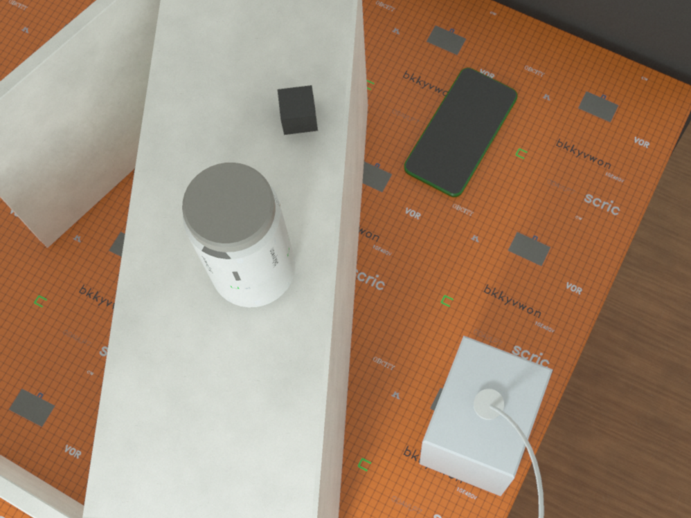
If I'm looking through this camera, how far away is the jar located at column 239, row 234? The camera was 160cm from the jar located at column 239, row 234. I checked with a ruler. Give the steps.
Depth = 160.0 cm (your figure)
Answer: 160.0 cm
